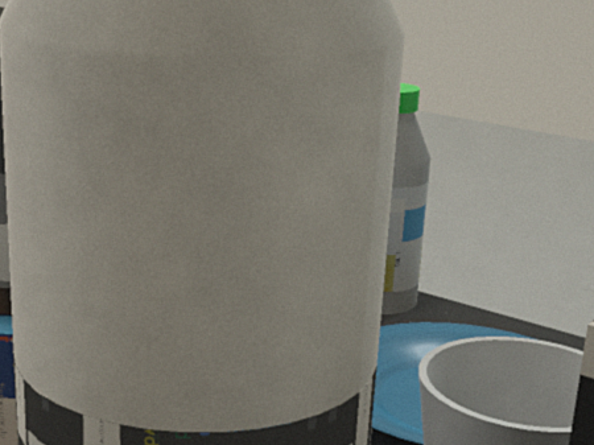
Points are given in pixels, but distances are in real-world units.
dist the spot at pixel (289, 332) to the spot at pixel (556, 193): 4191 millimeters
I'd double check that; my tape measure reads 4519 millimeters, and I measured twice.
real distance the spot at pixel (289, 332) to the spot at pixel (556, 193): 4519 millimeters
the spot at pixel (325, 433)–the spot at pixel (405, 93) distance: 486 millimeters
